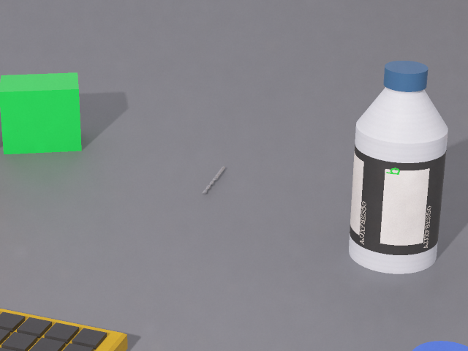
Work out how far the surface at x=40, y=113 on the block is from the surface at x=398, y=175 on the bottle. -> About 361 millimeters apart.
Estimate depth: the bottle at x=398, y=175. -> Approximately 784 millimeters.
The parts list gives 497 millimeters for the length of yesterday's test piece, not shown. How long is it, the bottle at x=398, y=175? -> 152 millimeters end to end.
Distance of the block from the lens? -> About 1001 millimeters.
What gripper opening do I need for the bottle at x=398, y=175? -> It's about 63 millimeters across.
